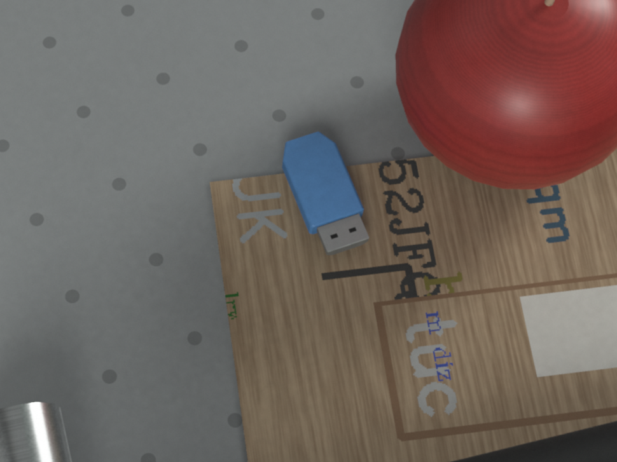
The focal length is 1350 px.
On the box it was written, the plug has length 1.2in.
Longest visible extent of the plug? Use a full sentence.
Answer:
The true length of the plug, not its pixel size, is 1.2in.
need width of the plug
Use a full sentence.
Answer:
The physical width of the plug comes out to 0.6in.
